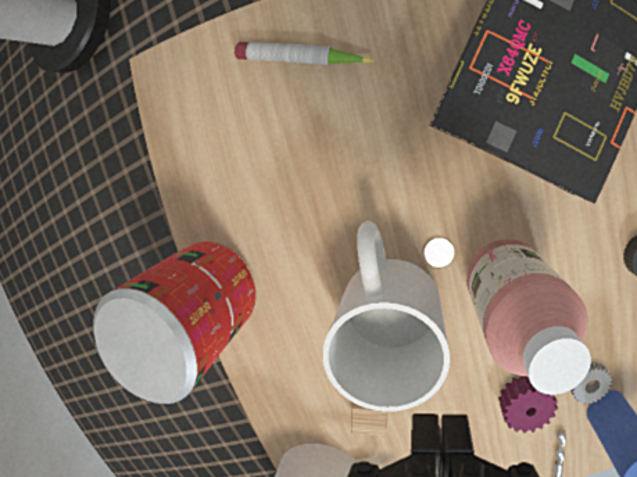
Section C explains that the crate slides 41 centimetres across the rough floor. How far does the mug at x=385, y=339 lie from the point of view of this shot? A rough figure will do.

about 30 centimetres

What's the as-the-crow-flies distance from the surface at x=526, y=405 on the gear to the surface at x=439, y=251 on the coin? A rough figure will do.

about 14 centimetres

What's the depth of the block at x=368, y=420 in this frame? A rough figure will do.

about 30 centimetres

